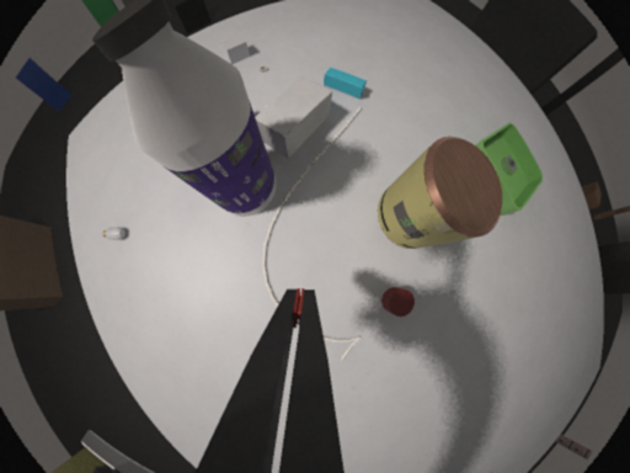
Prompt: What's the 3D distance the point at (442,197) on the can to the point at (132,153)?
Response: Approximately 0.372 m.

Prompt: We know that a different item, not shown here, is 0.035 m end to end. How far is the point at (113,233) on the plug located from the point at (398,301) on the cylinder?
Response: That's roughly 0.337 m.

